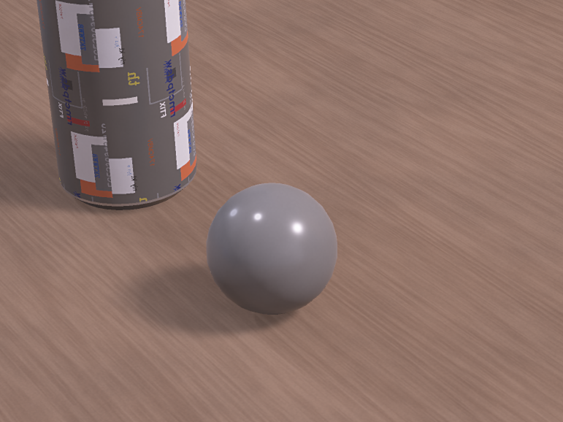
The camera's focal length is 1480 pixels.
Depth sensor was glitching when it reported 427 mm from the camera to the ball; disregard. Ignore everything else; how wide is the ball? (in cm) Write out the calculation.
Depth: about 47.2 cm
Opposite edges: (225, 202), (318, 295)
Apparent span = sqrt((318 - 225)^2 + (295 - 202)^2) = 132 px
Physical span = depth * apparent span / focal length = 47.2 * 132 / 1480 = 4.2 cm
